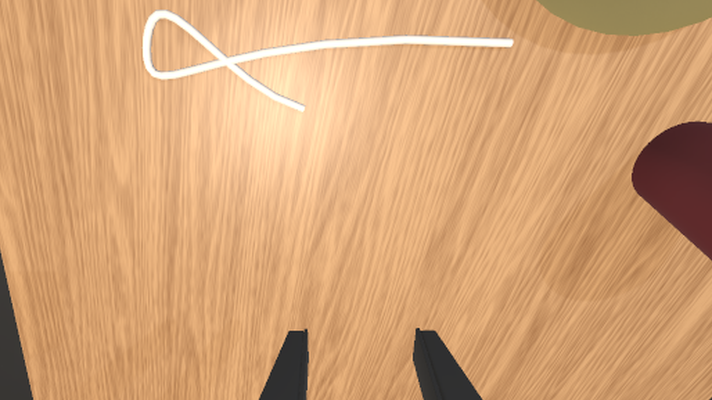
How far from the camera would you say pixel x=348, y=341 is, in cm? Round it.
30 cm

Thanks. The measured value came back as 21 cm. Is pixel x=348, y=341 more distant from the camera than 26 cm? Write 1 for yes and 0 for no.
0

